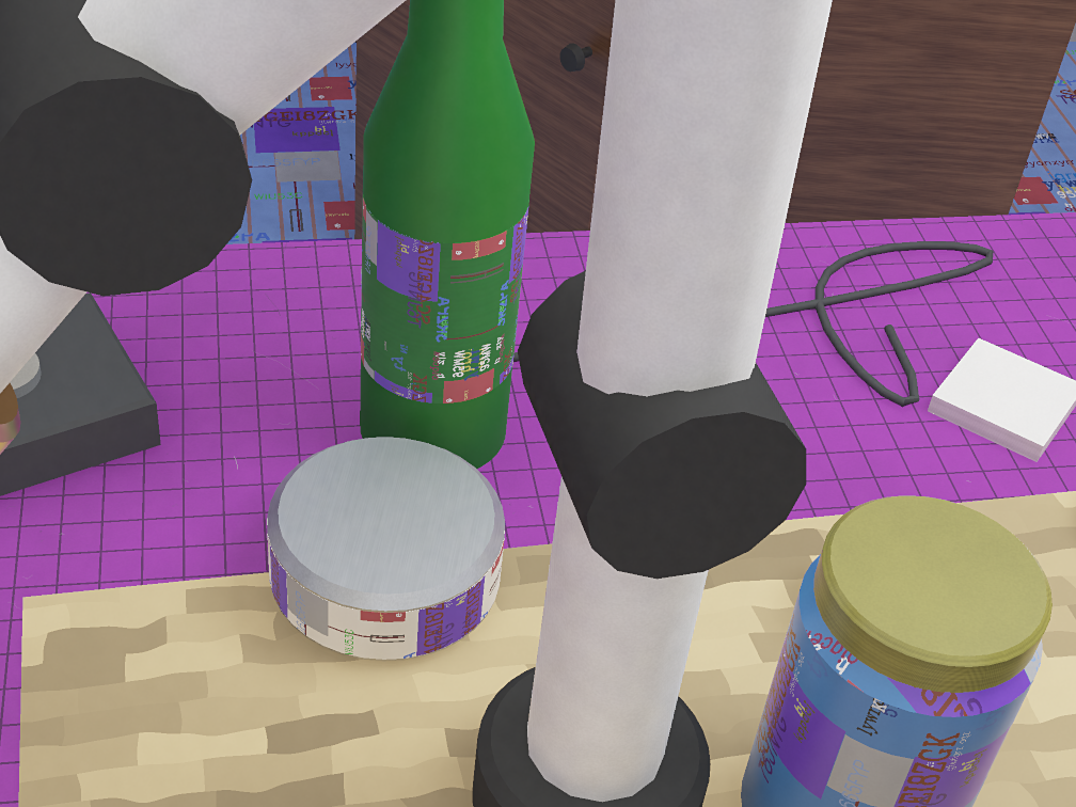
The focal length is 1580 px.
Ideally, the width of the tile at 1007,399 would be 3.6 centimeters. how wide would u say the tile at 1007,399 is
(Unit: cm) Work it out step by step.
Depth ≈ 66.2 cm
Opposite edges: (951, 372), (1063, 424)
Size in the image = √((1063 - 951)² + (424 - 372)²) = 123 px
Physical size = depth × size in the image / focal length = 66.2 × 123 / 1580 = 5.2 cm
